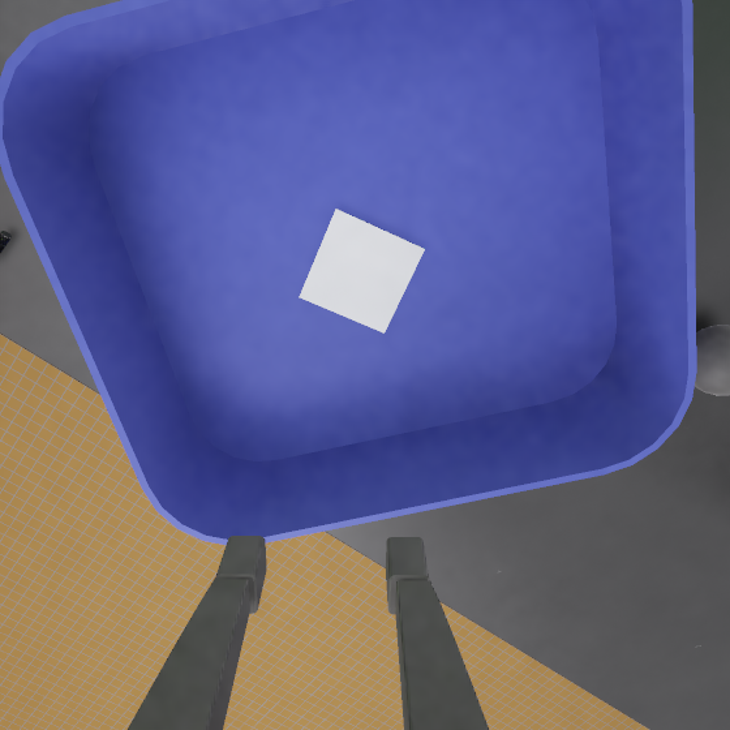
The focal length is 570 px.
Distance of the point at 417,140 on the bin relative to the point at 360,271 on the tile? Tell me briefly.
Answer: Close to 7.9 cm.
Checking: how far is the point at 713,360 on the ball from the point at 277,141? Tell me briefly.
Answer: That's roughly 27.6 cm.
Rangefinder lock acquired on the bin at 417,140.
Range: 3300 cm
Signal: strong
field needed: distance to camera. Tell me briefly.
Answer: 3300 cm can't be right. It looks like about 31.1 cm.
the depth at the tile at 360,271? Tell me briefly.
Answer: I'd say 33.5 cm.
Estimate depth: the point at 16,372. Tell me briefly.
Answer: Close to 109.4 cm.
